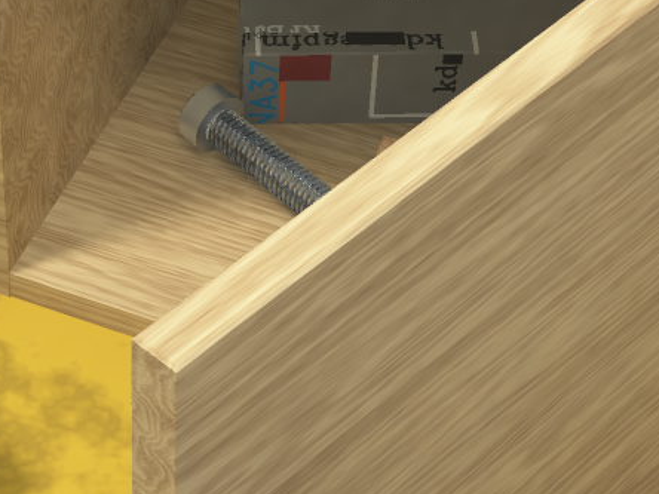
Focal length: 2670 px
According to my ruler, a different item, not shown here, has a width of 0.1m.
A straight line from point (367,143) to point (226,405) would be 0.44m long.
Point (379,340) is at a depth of 0.66m.
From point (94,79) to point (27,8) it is 0.09m.
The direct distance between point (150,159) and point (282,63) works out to 0.06m.
